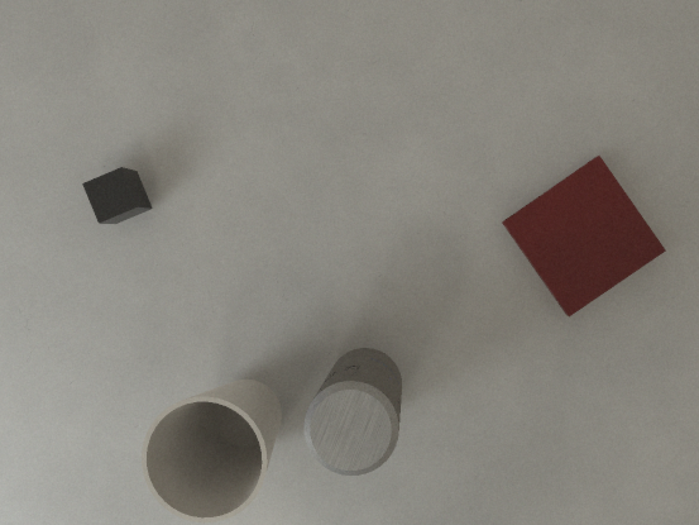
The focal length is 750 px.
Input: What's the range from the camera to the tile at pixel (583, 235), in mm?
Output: 523 mm.
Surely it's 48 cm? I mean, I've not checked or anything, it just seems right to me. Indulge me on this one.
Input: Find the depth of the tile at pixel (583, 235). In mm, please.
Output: 523 mm.
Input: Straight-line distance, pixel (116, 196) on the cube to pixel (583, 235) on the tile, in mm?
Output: 327 mm.
